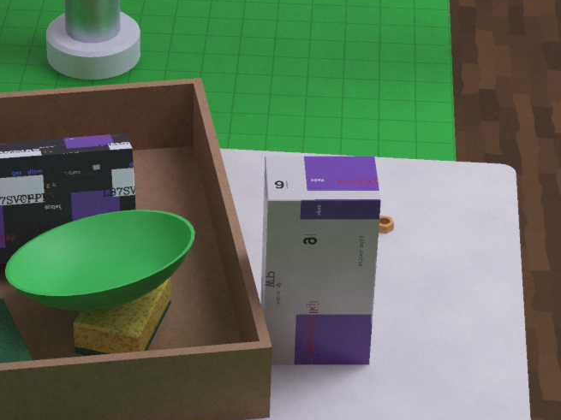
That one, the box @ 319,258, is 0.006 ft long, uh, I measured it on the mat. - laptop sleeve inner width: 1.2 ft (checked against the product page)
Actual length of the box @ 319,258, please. About 0.6 ft, going by the photo. Is 0.006 ft a typo?
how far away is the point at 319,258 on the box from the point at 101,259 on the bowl 0.7 ft
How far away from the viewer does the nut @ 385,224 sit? 6 ft
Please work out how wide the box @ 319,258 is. 0.3 ft
